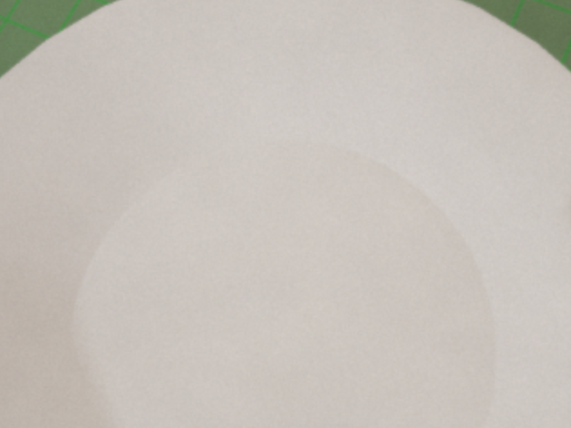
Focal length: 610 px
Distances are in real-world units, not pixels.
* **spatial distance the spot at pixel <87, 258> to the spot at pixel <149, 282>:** 20 mm
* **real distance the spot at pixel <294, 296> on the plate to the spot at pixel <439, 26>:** 85 mm
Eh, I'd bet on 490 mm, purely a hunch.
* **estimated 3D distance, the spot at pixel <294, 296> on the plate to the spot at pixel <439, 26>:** 85 mm
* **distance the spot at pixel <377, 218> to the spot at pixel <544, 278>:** 48 mm
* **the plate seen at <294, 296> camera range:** 172 mm
